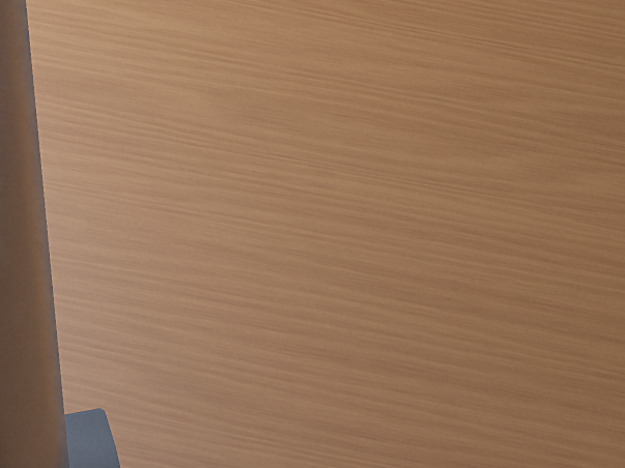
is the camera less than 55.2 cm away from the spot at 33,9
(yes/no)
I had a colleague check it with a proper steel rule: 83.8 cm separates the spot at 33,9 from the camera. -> no
